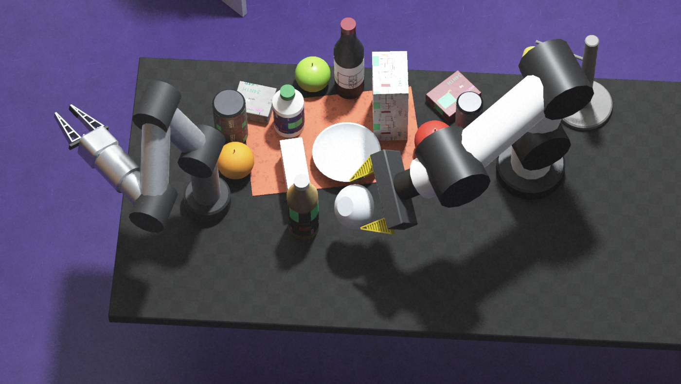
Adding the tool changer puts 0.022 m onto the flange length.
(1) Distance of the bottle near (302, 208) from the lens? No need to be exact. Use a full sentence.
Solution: The bottle near (302, 208) has a depth from the camera of 4.9 m.
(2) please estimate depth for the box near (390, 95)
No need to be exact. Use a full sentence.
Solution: The camera sees the box near (390, 95) at a depth of 4.9 m.
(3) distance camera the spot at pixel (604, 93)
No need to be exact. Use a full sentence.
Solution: The depth of the spot at pixel (604, 93) is 5.1 m.
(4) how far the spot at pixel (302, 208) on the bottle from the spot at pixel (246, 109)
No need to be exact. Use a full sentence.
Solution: The Euclidean distance from the spot at pixel (302, 208) on the bottle to the spot at pixel (246, 109) measures 0.3 m.
